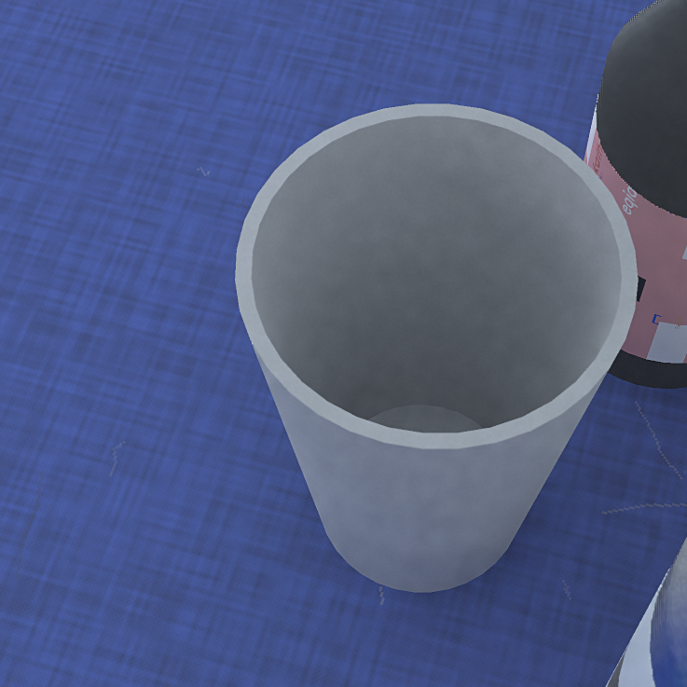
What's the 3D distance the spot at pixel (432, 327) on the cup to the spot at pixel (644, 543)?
~78 mm

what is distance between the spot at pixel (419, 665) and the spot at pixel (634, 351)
96 mm

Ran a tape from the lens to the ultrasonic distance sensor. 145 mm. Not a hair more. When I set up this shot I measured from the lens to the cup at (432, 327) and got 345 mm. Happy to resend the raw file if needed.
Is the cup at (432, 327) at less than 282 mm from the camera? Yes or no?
No

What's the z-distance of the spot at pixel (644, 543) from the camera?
360 mm from the camera.

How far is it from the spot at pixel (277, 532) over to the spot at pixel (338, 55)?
155 mm

